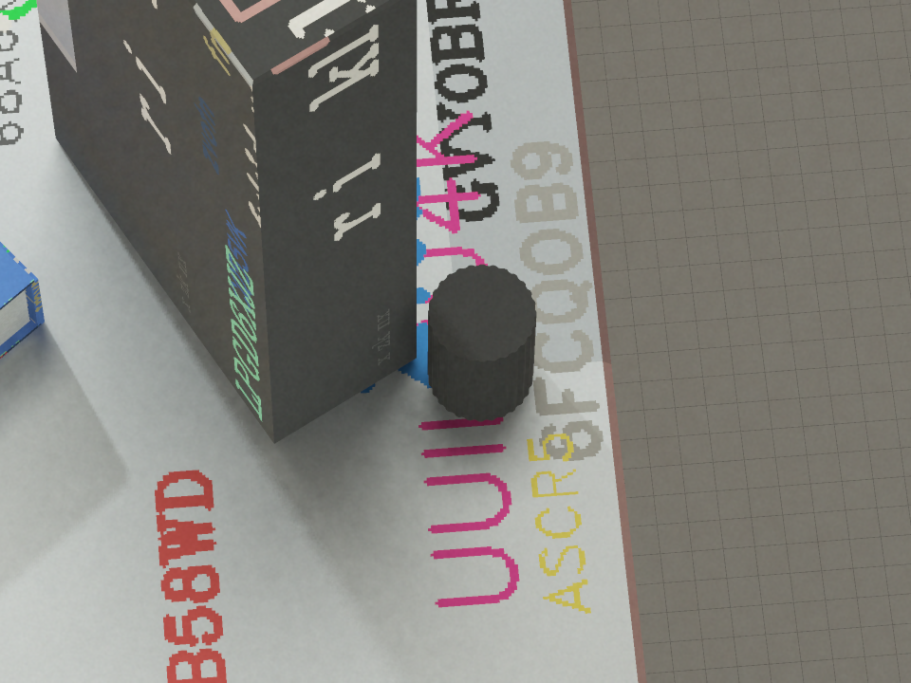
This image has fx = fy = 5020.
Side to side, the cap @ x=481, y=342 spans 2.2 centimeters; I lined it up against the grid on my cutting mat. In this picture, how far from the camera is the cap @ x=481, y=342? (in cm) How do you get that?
Real size ~ 2.2 cm (from the question)
Endpoints: (428, 342), (534, 342)
Size in the image = 534 - 428 = 106 px
Depth = focal length * real size / size in the image = 5020 * 2.2 / 106 = 104.2 cm
